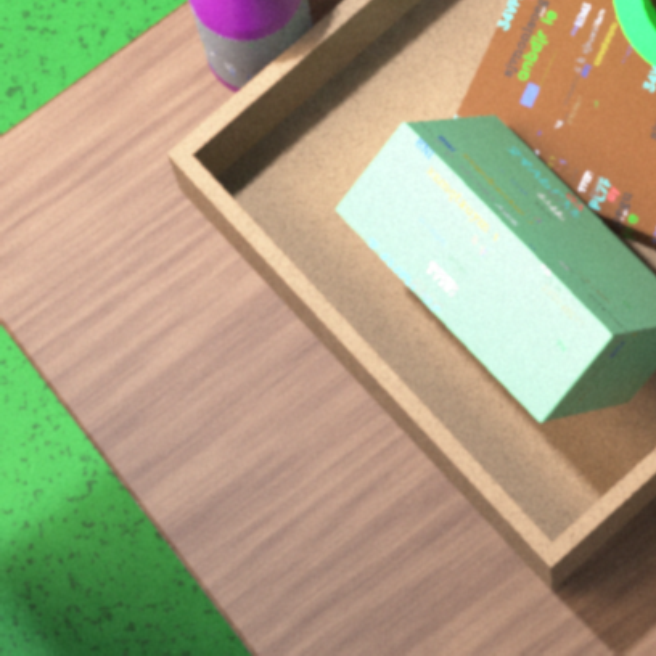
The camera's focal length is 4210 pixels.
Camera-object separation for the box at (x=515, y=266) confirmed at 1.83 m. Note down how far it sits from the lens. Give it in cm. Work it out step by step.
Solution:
Depth ~ 183.0 cm (as stated)
There's nothing to calculate: the depth is 183.0 cm.
